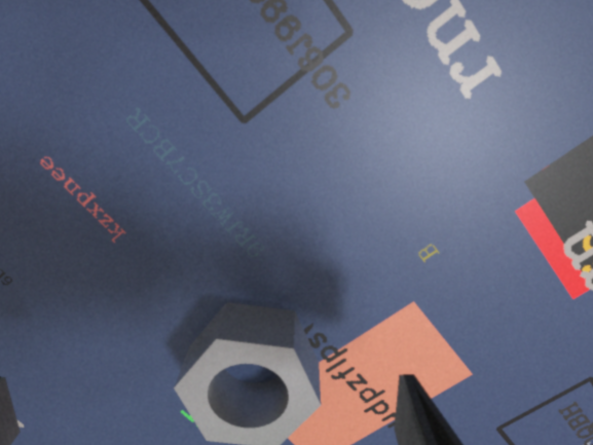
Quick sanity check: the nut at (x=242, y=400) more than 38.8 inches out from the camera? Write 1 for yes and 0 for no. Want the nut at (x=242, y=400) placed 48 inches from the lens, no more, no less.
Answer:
0
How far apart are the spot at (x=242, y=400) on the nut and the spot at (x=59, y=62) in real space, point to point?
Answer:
approx. 4.5 inches
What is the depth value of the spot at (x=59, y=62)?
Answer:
approx. 4.9 inches
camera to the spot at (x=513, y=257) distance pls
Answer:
approx. 5.7 inches
